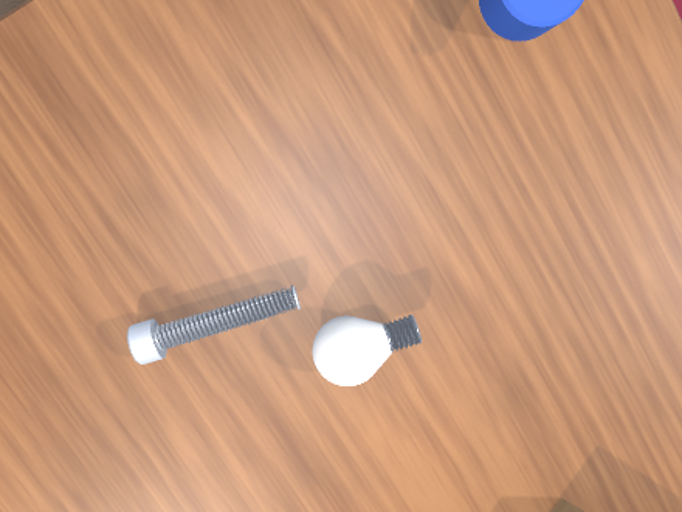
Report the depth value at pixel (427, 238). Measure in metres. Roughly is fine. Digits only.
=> 0.23
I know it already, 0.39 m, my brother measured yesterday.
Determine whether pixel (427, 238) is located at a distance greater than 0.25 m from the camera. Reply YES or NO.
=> YES
